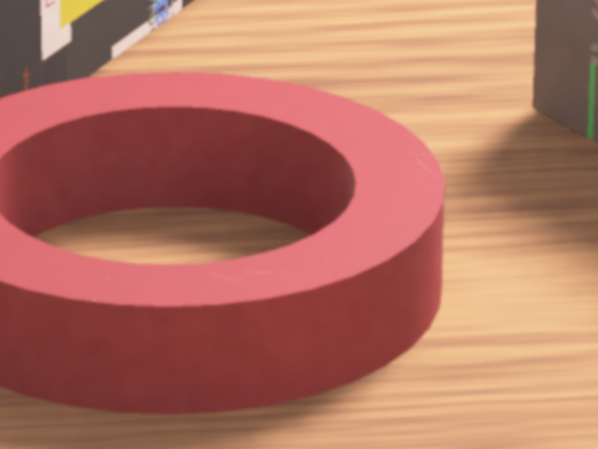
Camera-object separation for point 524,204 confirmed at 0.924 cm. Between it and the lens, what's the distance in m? About 0.924m, going by the photo. Is 0.924 cm a typo?
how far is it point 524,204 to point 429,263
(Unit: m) 0.066m.
